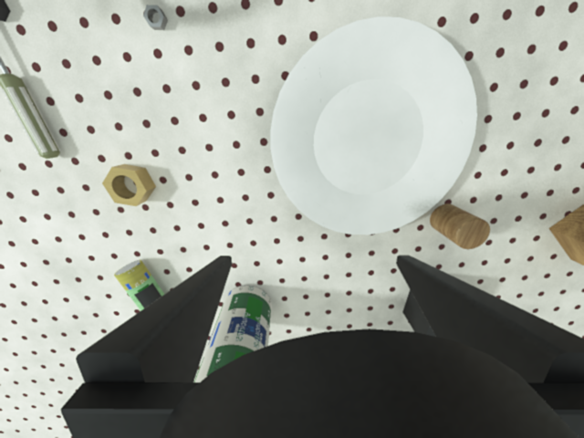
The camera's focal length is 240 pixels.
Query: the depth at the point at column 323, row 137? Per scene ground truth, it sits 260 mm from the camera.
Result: 260 mm
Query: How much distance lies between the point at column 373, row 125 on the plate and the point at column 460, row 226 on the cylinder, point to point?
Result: ~139 mm
